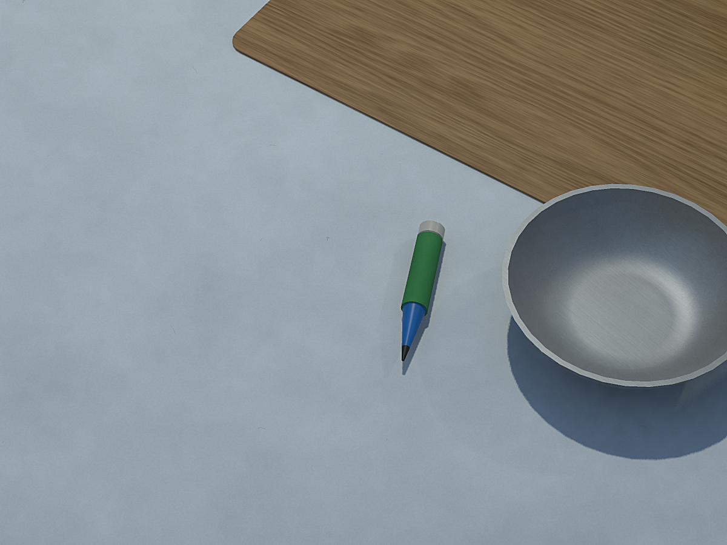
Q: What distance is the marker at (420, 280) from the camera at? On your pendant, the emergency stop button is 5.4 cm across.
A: Roughly 81 cm
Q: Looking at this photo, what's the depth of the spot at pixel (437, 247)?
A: Roughly 82.6 cm
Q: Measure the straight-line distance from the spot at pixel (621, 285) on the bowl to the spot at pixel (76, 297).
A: Roughly 28.5 cm
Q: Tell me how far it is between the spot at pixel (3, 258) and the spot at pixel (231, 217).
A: Roughly 12.3 cm
